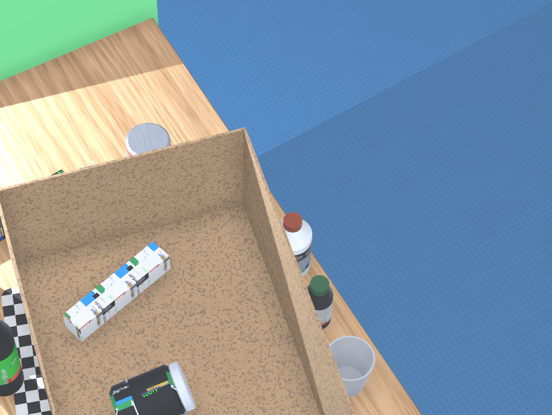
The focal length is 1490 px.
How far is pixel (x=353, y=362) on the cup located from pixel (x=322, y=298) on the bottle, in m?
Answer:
0.11 metres
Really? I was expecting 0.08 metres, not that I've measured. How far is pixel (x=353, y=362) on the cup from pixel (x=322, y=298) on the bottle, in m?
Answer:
0.11 metres
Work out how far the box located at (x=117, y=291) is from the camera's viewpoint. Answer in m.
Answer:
2.38 metres
